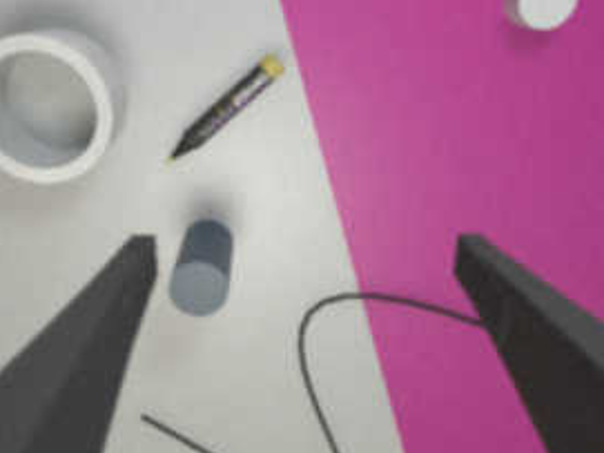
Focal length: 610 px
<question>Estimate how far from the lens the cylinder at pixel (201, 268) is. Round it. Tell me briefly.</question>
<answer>39 centimetres from the camera.</answer>
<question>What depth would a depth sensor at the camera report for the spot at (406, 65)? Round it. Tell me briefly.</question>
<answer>Roughly 43 centimetres.</answer>
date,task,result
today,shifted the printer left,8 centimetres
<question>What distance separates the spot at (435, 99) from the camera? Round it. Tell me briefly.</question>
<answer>44 centimetres or so.</answer>
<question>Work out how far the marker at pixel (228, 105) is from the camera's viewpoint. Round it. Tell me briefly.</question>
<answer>41 centimetres.</answer>
